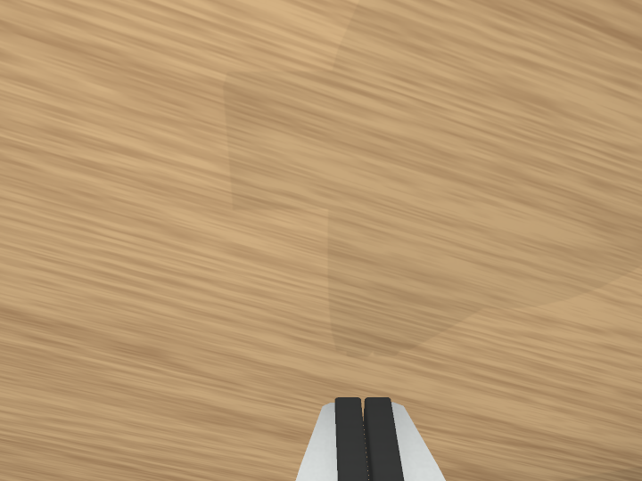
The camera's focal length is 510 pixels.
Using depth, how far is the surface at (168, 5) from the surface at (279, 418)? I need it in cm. Approximately 10.3 cm.
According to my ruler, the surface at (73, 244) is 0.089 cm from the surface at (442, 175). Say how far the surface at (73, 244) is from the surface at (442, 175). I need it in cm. It looks closer to 8.2 cm, so I'd double-check that 0.089 cm.
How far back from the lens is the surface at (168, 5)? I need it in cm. Approximately 9.1 cm.
